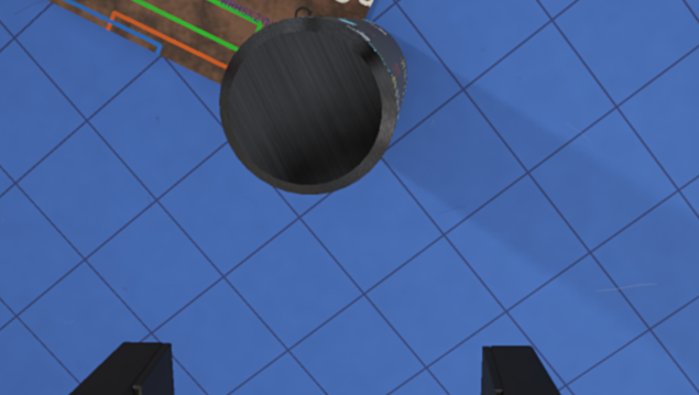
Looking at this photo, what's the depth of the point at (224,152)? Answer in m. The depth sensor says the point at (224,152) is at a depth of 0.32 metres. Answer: The depth is 0.32 metres.
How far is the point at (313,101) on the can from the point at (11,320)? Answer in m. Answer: It comes to 0.24 metres.
